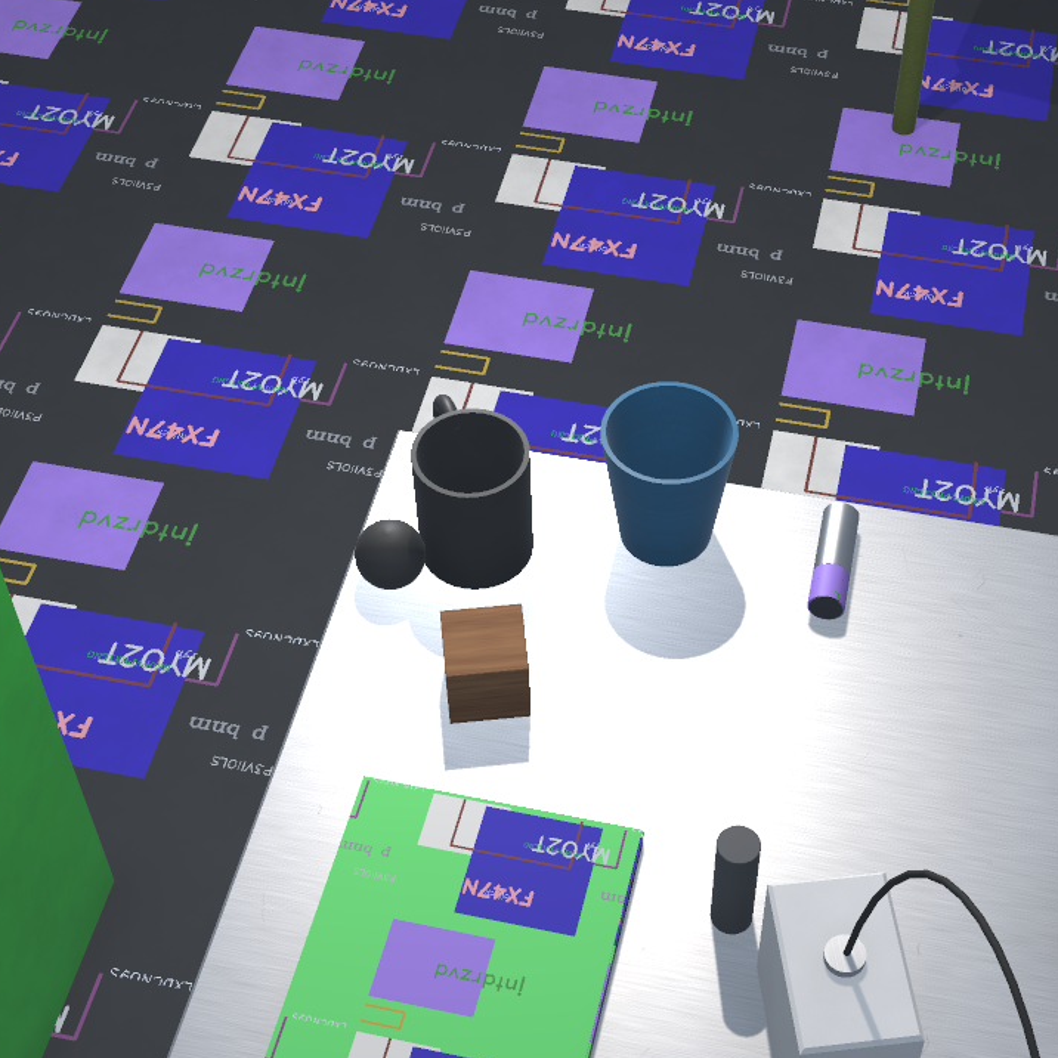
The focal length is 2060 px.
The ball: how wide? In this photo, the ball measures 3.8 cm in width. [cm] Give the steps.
Real size = 3.8 cm, as given
There's nothing to calculate: the width is 3.8 cm.
